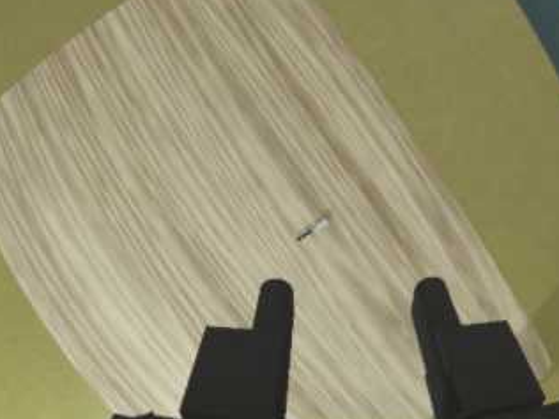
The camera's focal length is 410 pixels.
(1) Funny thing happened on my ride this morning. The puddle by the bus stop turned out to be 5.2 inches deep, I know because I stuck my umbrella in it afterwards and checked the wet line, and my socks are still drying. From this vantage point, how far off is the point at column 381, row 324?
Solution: 15.2 inches
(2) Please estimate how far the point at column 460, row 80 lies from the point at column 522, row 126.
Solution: 3.6 inches
